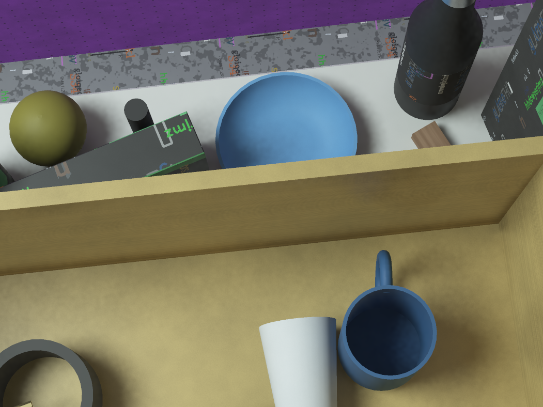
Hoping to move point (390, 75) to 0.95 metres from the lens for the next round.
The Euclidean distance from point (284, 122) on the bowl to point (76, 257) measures 0.22 metres.
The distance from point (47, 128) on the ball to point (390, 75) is 0.31 metres.
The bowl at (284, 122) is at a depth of 1.05 metres.
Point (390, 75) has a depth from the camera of 1.06 metres.
